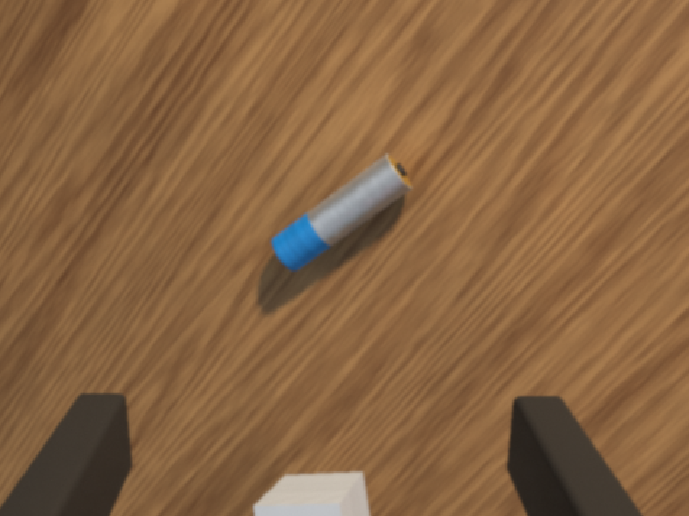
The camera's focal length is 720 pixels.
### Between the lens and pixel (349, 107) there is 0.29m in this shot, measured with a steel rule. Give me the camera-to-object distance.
0.29m.

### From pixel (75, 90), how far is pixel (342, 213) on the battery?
0.14m.

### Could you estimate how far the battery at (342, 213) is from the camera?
0.28m.

